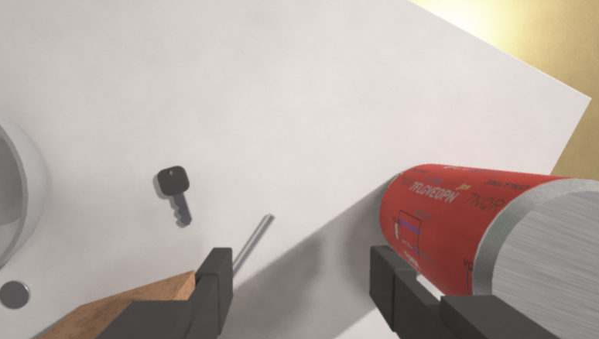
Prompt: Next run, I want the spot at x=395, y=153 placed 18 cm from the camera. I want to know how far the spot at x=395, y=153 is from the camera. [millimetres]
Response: 212 mm.

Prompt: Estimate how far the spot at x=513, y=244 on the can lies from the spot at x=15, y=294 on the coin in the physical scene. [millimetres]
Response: 306 mm.

